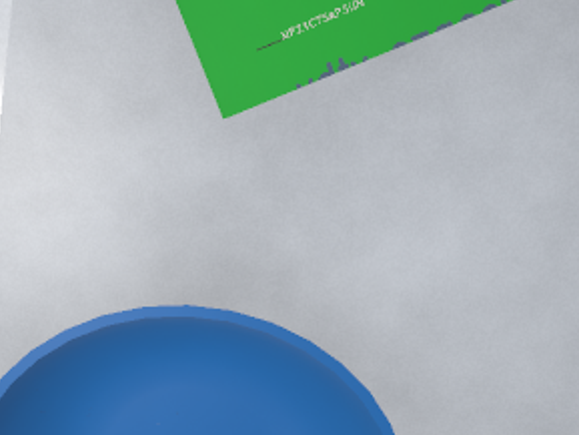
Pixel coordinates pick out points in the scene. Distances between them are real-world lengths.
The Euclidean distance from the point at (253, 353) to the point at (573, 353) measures 3.8in.
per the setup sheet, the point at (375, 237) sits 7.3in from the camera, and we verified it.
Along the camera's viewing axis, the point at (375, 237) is 7.3in out.
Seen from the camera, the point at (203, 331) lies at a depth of 6.9in.
